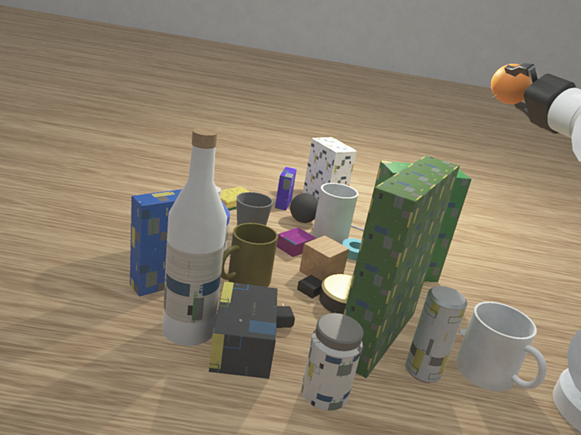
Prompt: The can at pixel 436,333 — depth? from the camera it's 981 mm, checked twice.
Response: 981 mm

